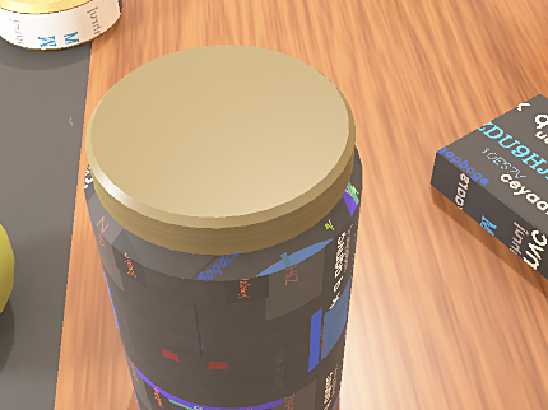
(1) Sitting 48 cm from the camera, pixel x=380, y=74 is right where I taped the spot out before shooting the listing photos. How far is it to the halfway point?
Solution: 24 cm
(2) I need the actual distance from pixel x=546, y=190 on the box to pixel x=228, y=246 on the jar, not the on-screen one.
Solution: 21.8 cm
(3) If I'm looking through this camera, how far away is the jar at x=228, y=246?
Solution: 21.4 cm
